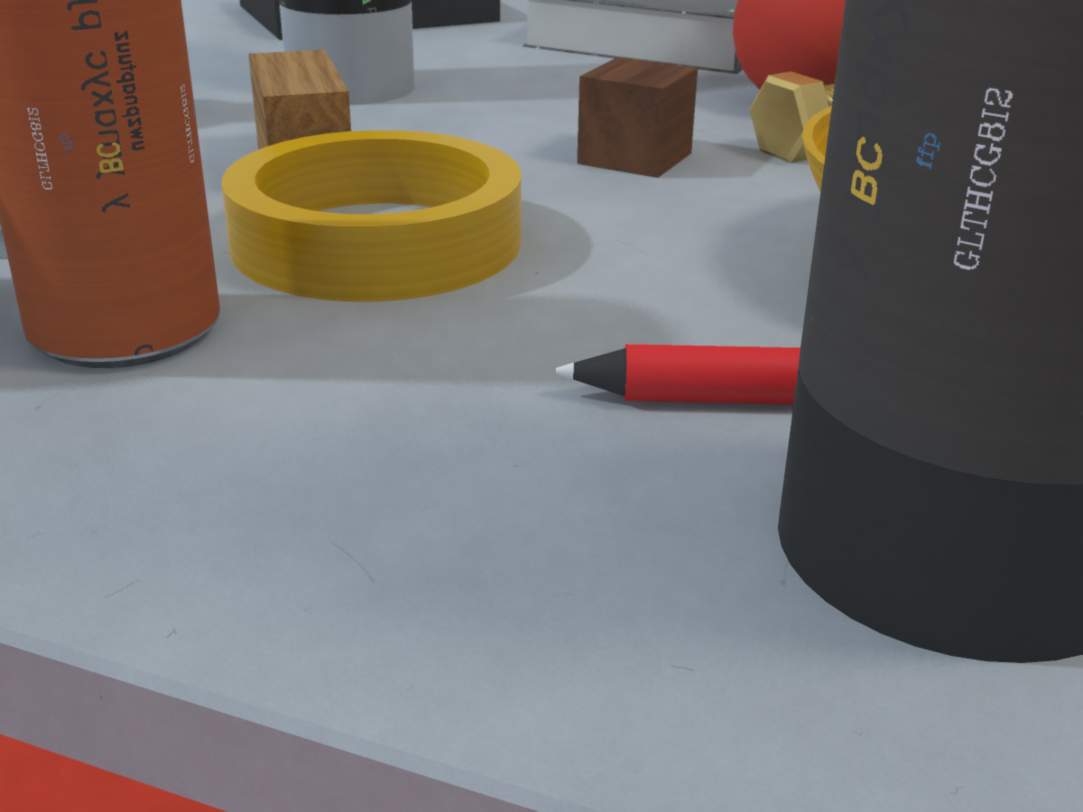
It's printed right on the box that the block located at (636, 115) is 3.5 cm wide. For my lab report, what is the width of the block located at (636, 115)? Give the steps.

Real span = 3.5 cm (given)
No estimate is needed, so the answer is 3.5 cm.
